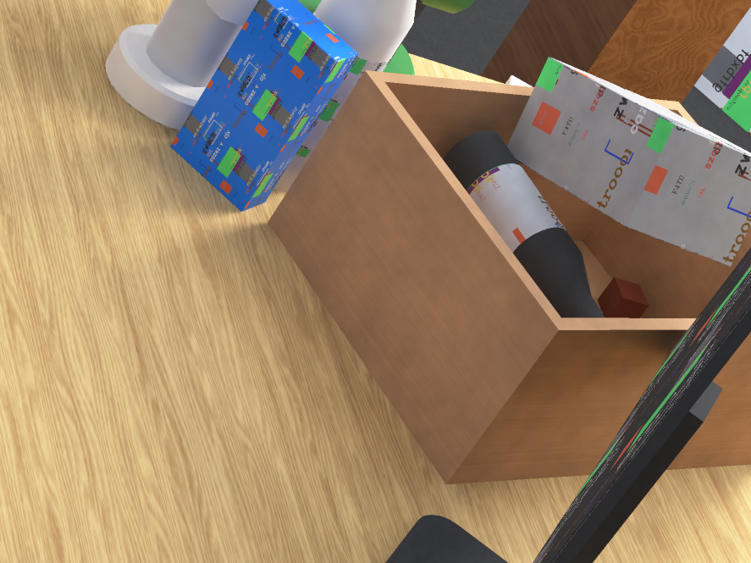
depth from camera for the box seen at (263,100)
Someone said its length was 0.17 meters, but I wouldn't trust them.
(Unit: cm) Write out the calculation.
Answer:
Actual span ≈ 17.2 cm
Endpoints: (210, 182), (315, 16)
Span in the image = √((315 - 210)² + (182 - 16)²) = 196 px
Focal length ≈ 2490 px
Depth = focal length × actual span / span in the image = 2490 × 17.2 / 196 = 218.5 cm
